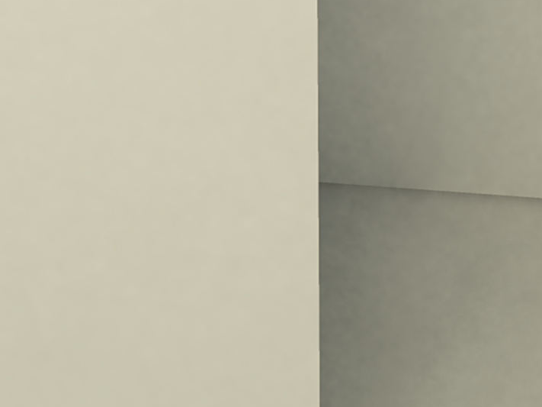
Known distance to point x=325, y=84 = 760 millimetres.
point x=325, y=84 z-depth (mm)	760
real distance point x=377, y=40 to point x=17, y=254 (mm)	309
